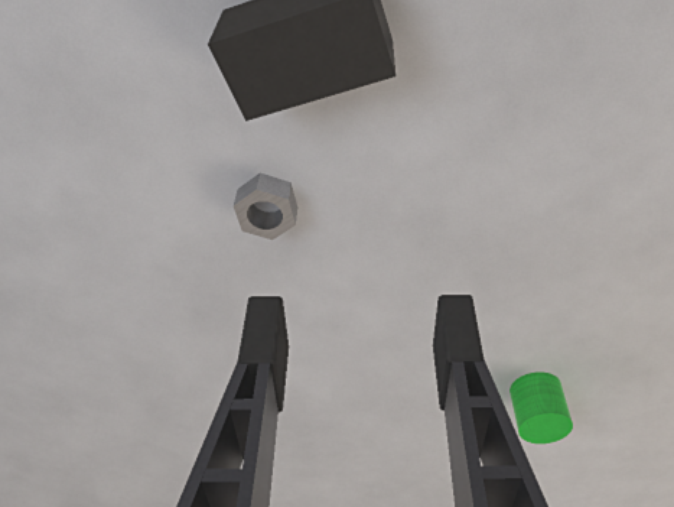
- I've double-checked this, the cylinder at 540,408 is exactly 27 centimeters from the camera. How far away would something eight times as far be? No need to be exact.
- 216 centimeters
